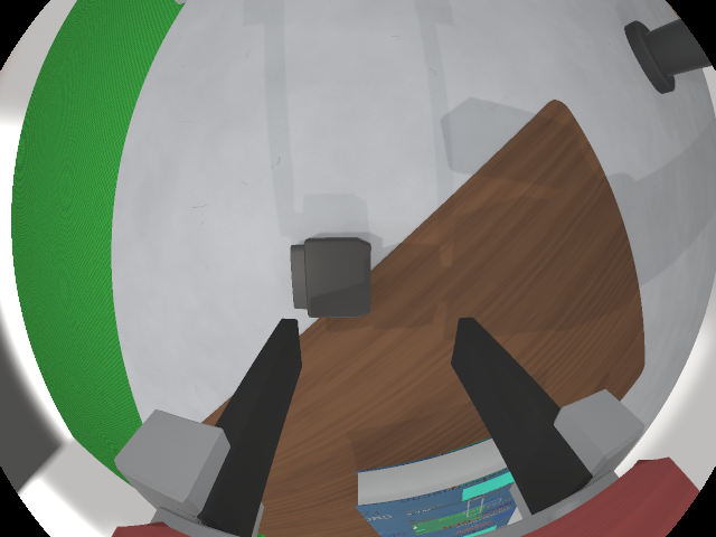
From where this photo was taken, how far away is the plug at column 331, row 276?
~113 millimetres
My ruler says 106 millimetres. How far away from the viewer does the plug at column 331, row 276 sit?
106 millimetres
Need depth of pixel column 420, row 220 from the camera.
~112 millimetres
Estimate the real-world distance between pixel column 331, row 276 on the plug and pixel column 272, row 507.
~271 millimetres
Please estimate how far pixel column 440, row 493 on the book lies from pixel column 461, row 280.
~145 millimetres
